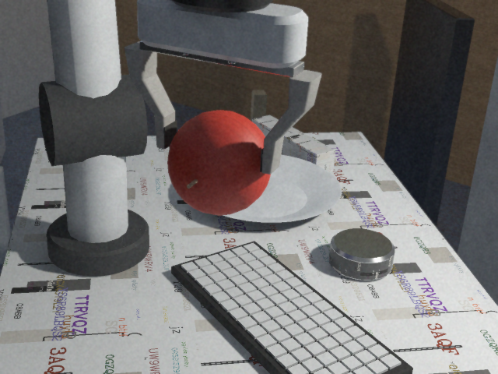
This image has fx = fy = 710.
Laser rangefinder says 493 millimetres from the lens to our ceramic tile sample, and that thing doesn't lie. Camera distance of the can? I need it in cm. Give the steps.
True size ~ 8.2 cm
Endpoints: (330, 249), (393, 260)
Apparent size = sqrt((393 - 330)**2 + (260 - 249)**2) = 64 px
Distance = focal length * true size / apparent size = 710 * 8.2 / 64 = 91.0 cm
